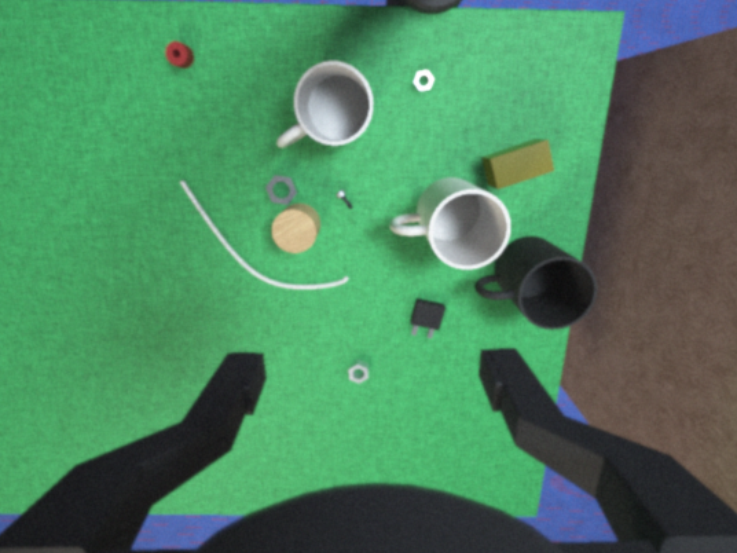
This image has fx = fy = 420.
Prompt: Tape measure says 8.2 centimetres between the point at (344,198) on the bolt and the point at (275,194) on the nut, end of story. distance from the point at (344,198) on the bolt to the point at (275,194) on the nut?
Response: 8.2 centimetres

